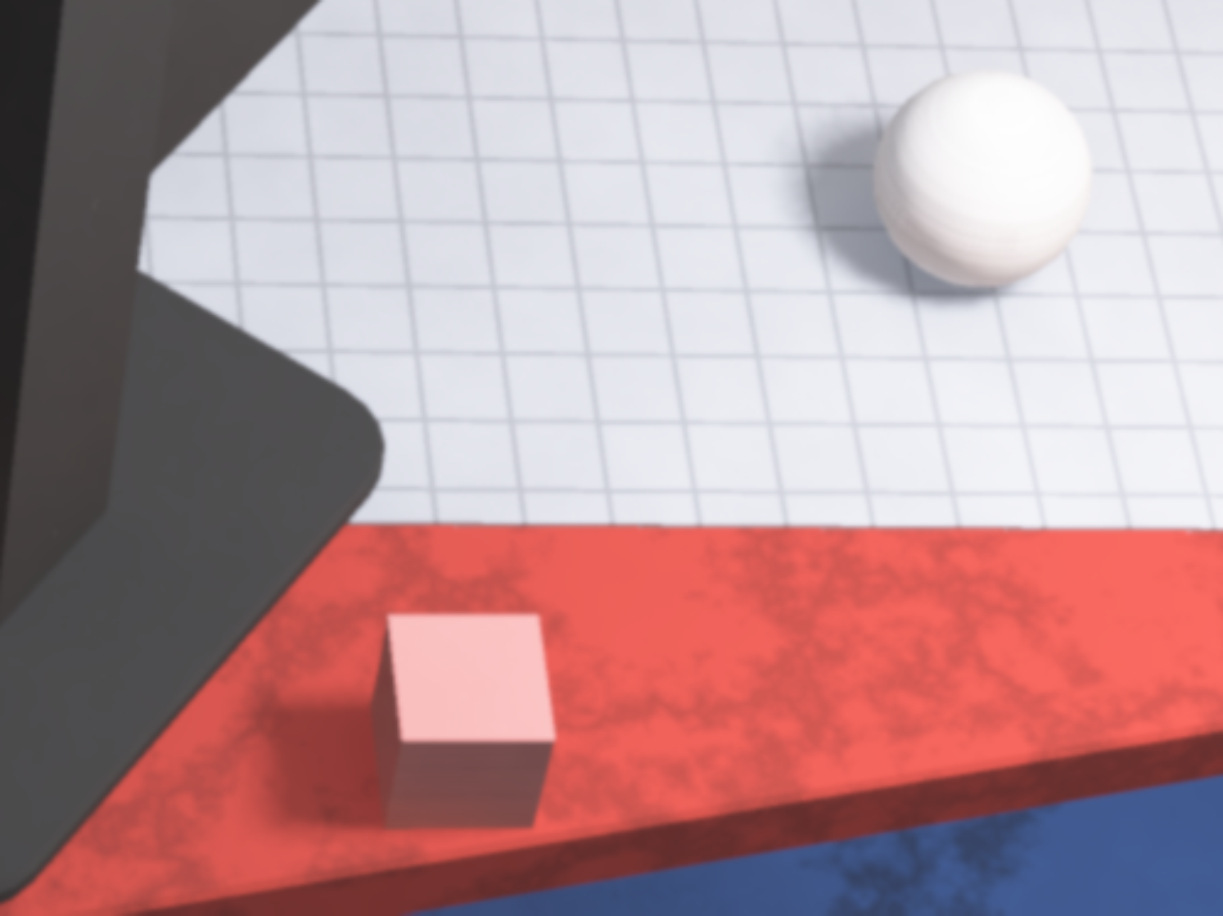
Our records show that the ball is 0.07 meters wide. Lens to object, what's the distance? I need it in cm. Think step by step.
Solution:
True span ≈ 7.0 cm (from the question)
Edge pixels: (875, 178), (1089, 178)
Apparent span = 1089 − 875 = 214 px
Focal length ≈ 5190 px
Depth = focal length × true span ÷ apparent span = 5190 × 7.0 ÷ 214 = 169.8 cm
